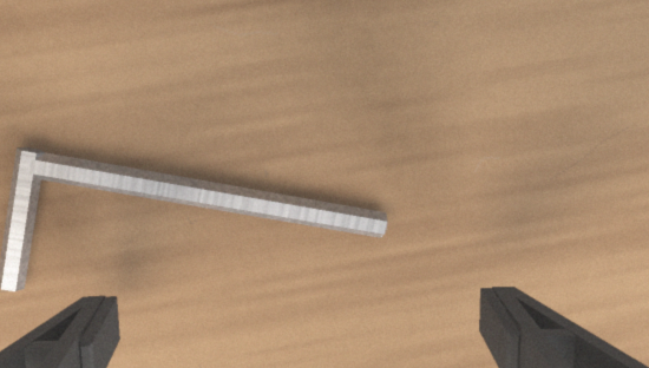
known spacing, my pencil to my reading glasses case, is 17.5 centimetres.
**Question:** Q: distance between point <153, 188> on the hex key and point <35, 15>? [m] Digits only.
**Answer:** 0.037

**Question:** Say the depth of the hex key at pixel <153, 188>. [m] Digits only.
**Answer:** 0.166

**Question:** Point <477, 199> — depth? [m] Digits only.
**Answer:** 0.18

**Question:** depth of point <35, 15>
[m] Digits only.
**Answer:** 0.162

